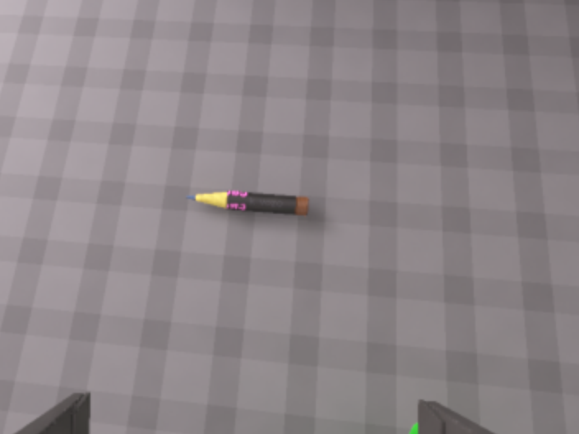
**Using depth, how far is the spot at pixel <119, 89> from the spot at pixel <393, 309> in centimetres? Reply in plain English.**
The 3D distance between the spot at pixel <119, 89> and the spot at pixel <393, 309> comes to 26.2 centimeters.

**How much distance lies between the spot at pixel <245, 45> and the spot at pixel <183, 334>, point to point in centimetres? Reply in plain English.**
As the crow flies, the spot at pixel <245, 45> to the spot at pixel <183, 334> is 23.2 centimeters.

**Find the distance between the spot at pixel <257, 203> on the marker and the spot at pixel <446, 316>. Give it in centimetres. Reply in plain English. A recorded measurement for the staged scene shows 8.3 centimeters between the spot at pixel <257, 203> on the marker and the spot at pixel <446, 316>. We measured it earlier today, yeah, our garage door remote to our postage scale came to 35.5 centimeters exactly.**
Taking depth into account, the spot at pixel <257, 203> on the marker and the spot at pixel <446, 316> are 8.3 centimeters apart.

